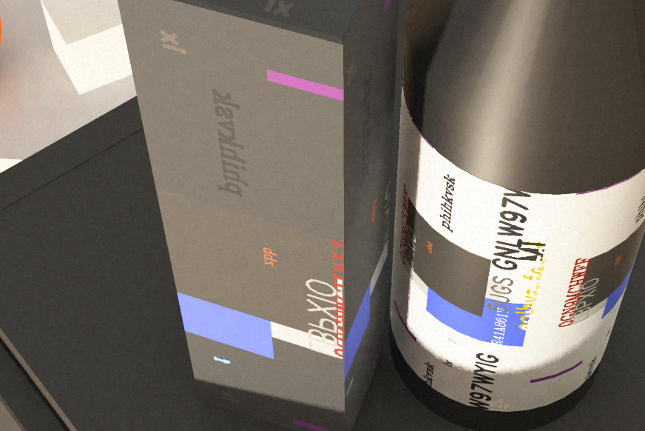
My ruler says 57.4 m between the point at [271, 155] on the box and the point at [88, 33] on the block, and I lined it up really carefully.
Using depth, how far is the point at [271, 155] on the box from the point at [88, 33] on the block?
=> About 57.4 cm, going by the photo. Is 57.4 m a typo?
